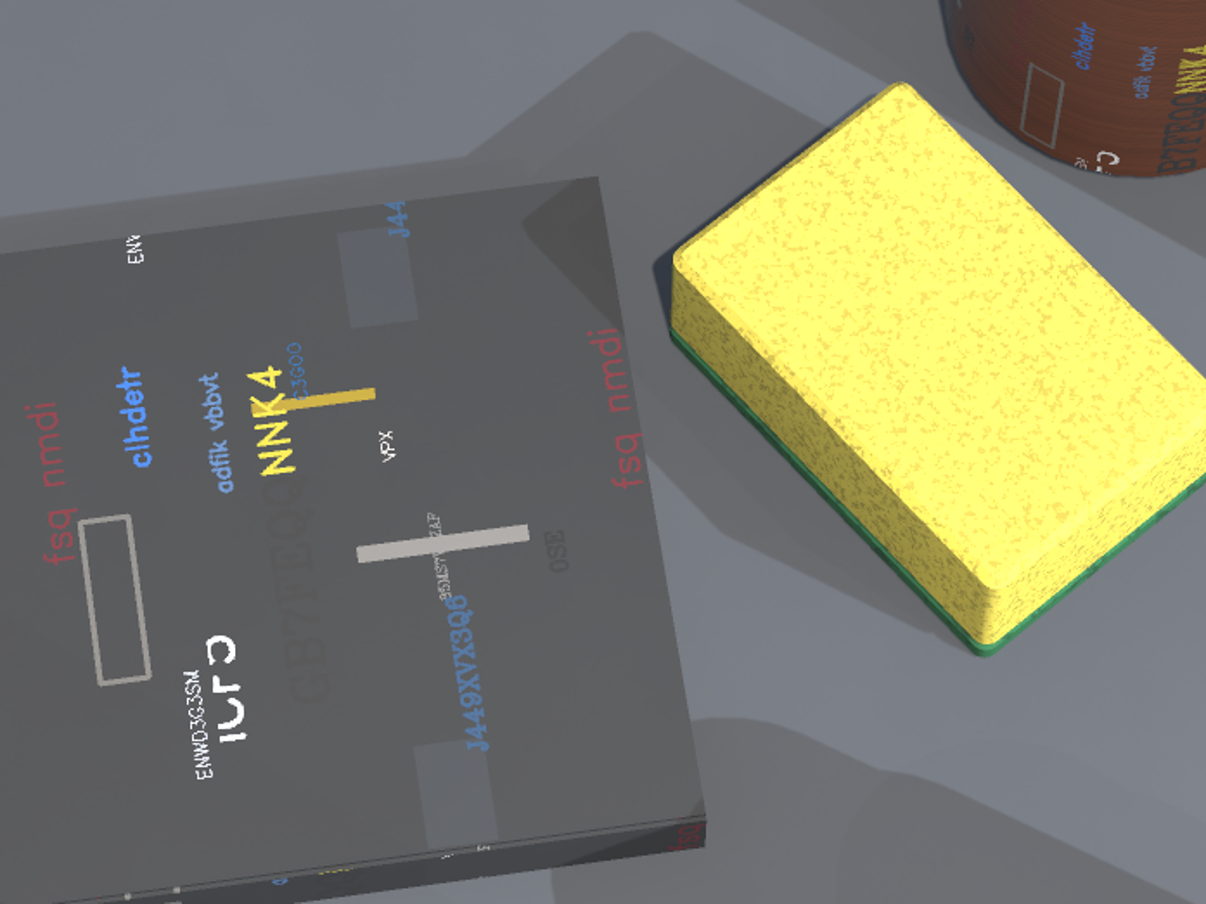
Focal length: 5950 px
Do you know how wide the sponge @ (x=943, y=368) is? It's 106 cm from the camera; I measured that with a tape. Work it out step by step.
Depth ≈ 106.0 cm (given)
Opposite edges: (815, 488), (1067, 243)
Size in pixels = sqrt((1067 - 815)^2 + (488 - 243)^2) = 351 px
Real size = depth * size in pixels / focal length = 106.0 * 351 / 5950 = 6.3 cm
